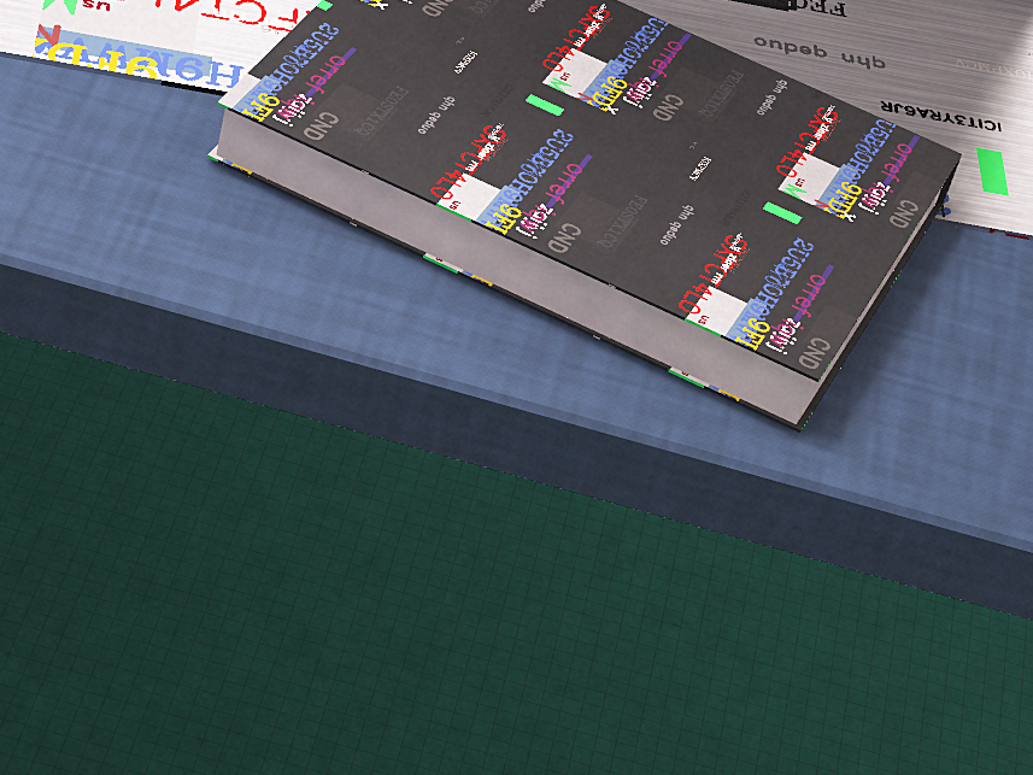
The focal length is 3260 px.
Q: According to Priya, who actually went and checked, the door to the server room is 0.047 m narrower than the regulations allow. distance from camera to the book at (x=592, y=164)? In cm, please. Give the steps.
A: Real size ≈ 19.3 cm
Edges: (299, 23), (885, 295)
Size in the image = √((885 - 299)² + (295 - 23)²) = 646 px
Depth = focal length × real size / size in the image = 3260 × 19.3 / 646 = 97.4 cm
